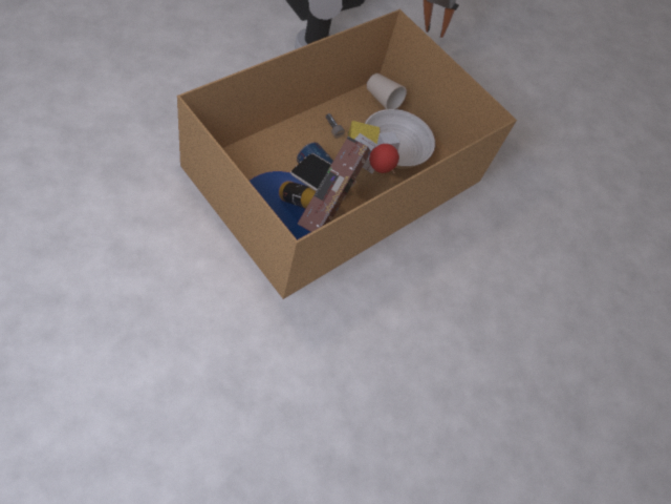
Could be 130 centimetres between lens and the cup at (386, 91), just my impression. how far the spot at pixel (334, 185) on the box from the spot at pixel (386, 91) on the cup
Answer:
41.8 centimetres
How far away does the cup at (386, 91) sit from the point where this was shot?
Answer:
The cup at (386, 91) sits about 152.9 centimetres away.
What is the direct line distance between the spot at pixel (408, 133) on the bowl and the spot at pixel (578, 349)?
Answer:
Approximately 64.7 centimetres.
